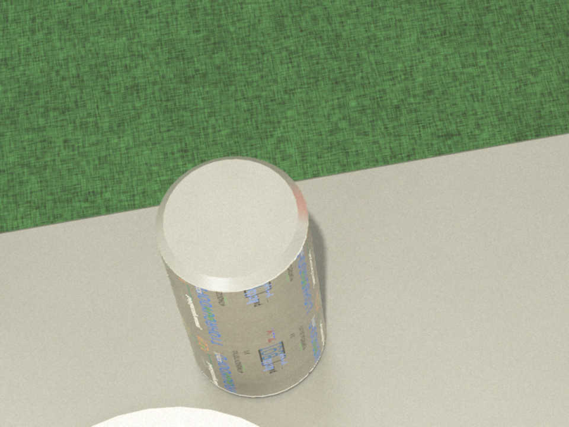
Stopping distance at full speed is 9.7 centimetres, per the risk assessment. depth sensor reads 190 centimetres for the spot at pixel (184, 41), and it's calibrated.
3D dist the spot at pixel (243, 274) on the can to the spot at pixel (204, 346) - 8.6 centimetres.
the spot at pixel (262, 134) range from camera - 182.8 centimetres.
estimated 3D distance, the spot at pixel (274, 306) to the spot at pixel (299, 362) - 7.5 centimetres.
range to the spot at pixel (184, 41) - 190 centimetres.
